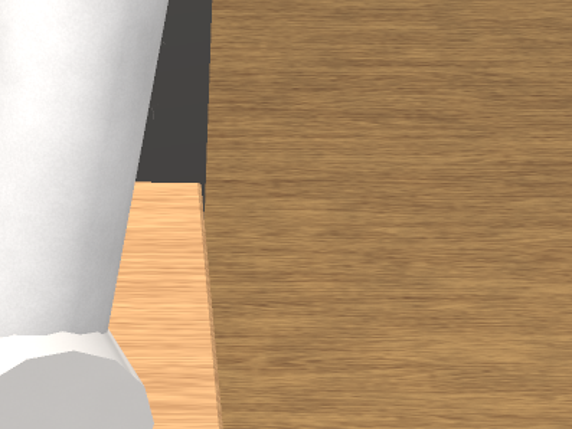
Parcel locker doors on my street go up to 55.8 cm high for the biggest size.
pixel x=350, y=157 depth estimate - 314.3 cm
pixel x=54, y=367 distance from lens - 74.4 cm
